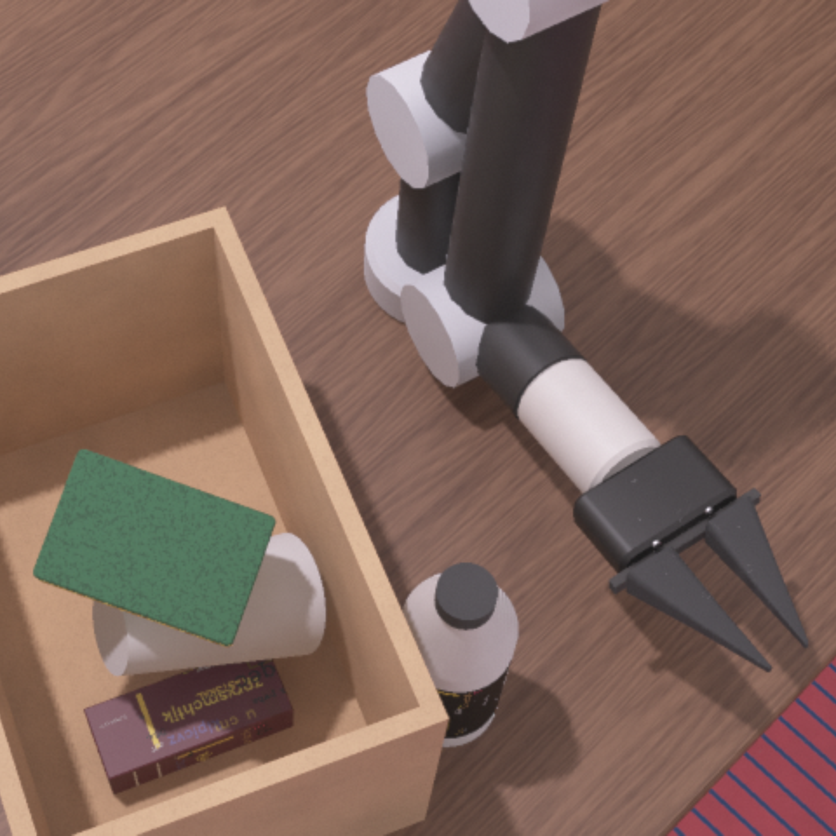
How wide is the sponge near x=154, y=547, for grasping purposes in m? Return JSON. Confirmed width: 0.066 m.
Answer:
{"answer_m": 0.066}
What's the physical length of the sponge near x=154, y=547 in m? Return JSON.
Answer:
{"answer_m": 0.103}
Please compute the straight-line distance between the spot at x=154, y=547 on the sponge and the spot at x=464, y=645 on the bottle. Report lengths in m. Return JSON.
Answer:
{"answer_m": 0.158}
